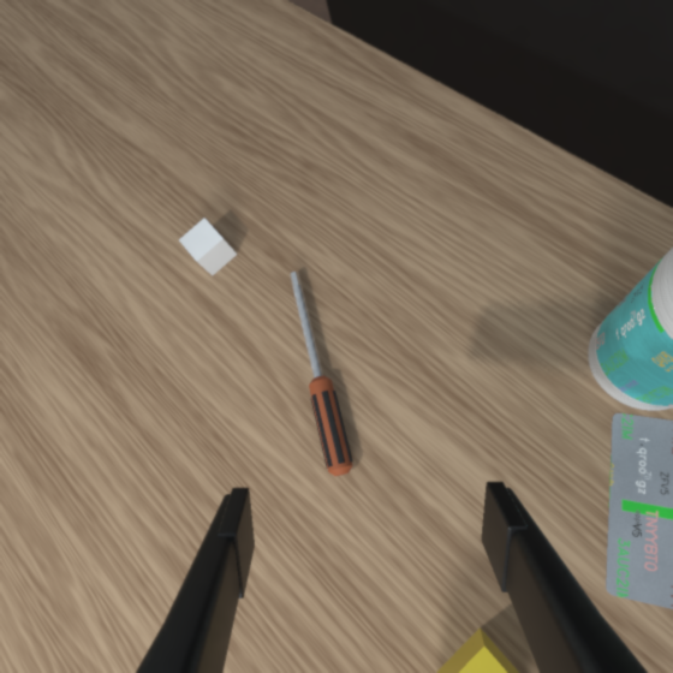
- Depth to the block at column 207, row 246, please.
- around 30.6 centimeters
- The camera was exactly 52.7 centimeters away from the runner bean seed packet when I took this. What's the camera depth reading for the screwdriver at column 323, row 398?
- around 26.8 centimeters
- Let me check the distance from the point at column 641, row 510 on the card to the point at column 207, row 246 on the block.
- around 27.8 centimeters
